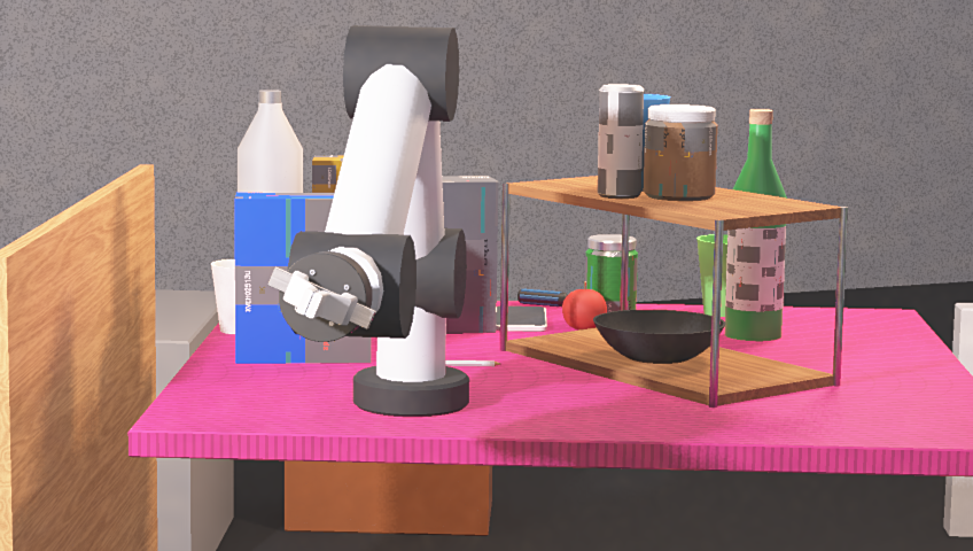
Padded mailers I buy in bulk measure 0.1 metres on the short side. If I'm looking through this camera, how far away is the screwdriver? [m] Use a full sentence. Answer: Relative to the camera, the screwdriver sits at a depth of 3.09 metres.
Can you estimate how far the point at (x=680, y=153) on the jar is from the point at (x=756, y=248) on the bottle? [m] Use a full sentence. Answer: Taking depth into account, the point at (x=756, y=248) on the bottle and the point at (x=680, y=153) on the jar are 0.31 metres apart.
